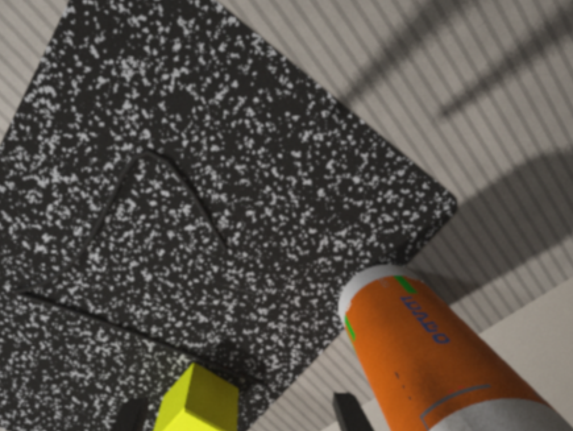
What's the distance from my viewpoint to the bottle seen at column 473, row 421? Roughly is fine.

5 inches

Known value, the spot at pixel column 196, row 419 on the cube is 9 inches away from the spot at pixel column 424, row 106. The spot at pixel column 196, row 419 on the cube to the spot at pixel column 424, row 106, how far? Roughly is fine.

9 inches

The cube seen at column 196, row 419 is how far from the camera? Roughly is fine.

8 inches

